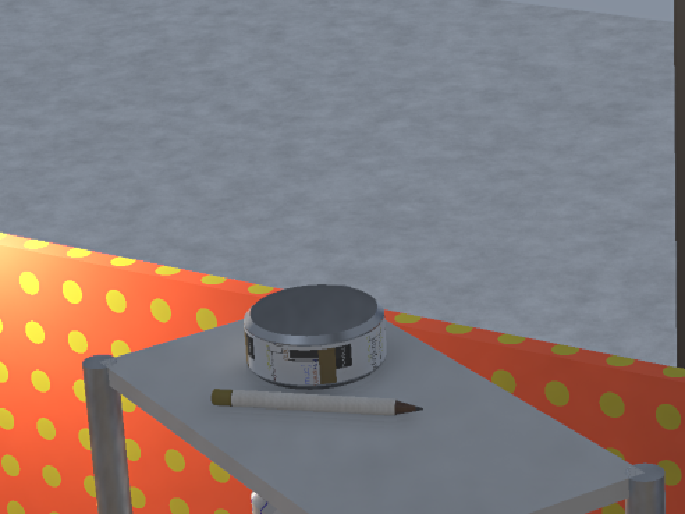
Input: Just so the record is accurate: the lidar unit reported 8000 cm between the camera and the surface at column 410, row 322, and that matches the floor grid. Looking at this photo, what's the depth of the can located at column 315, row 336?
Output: Roughly 159 cm
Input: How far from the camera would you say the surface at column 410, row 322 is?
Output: It looks closer to 200 cm, so I'd double-check that 8000 cm.
